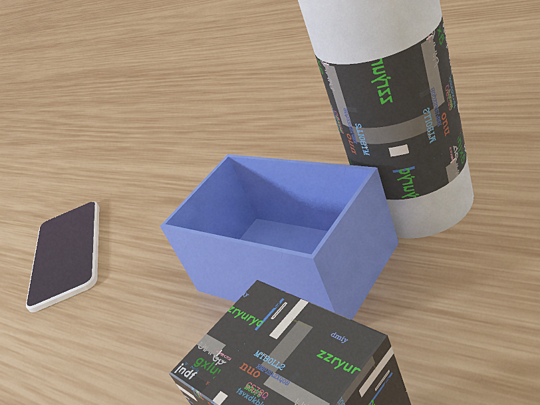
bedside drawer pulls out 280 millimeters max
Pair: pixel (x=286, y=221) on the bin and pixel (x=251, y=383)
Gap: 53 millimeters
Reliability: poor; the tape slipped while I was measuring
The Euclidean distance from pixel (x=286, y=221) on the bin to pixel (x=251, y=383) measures 286 millimeters.
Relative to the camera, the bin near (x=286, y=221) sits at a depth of 529 millimeters.
